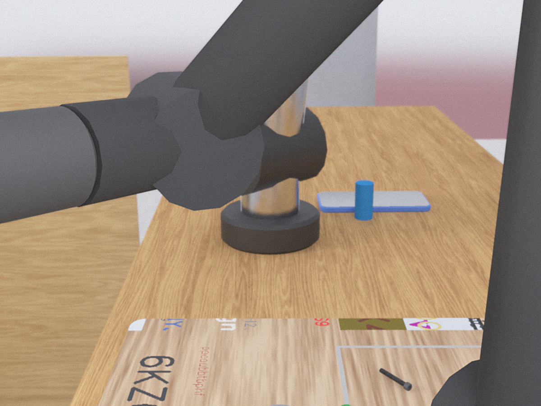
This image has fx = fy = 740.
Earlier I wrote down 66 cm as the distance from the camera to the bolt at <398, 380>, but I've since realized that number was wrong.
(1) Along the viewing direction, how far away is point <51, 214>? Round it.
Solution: about 152 cm
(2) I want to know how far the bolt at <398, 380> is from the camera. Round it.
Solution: about 58 cm
